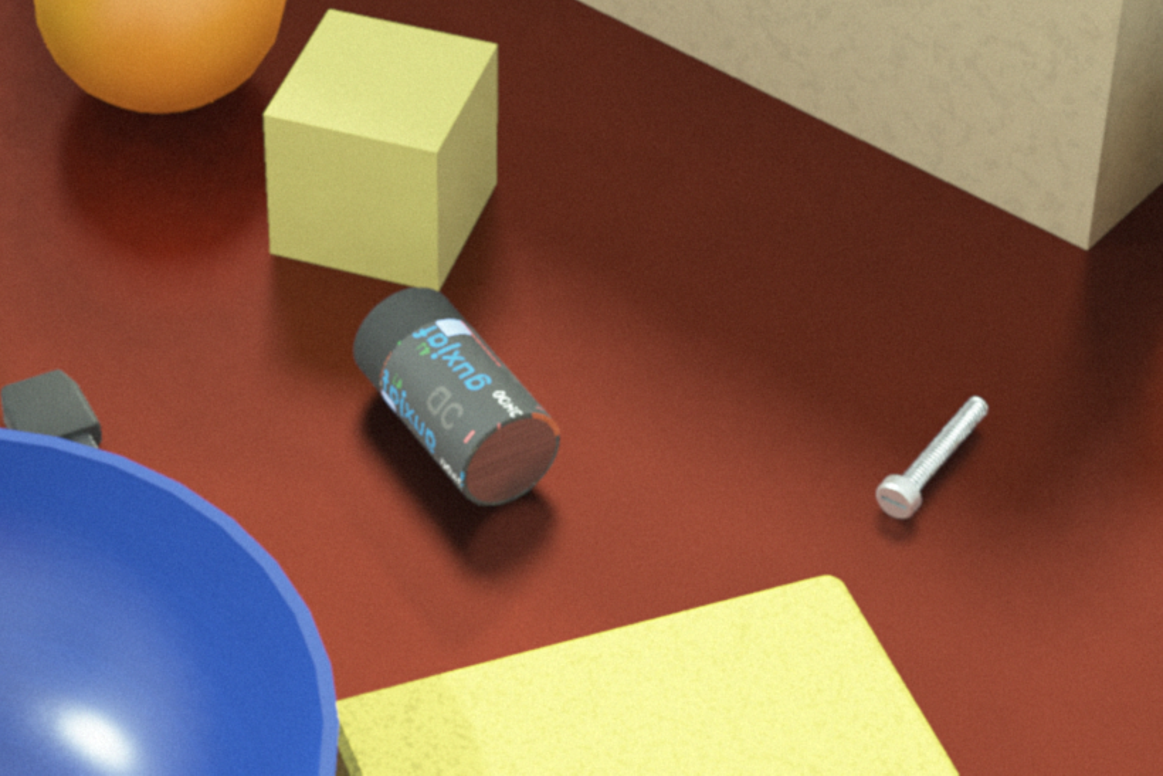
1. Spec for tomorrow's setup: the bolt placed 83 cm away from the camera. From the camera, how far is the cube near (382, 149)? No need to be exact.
87 cm
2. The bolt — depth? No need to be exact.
82 cm
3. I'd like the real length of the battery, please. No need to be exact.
6 cm
